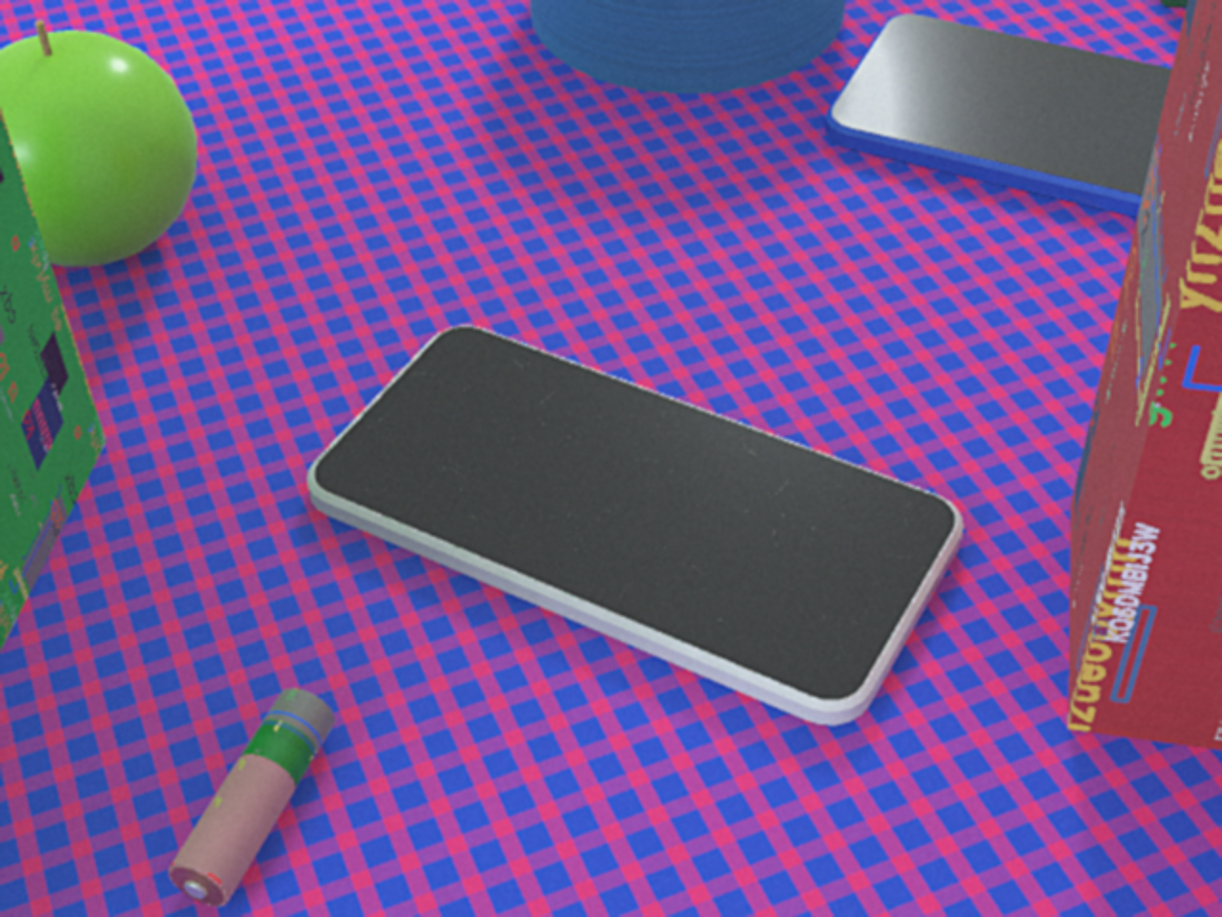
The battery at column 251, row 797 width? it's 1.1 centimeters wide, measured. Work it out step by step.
Actual size = 1.1 cm (given)
So the width is 1.1 cm.
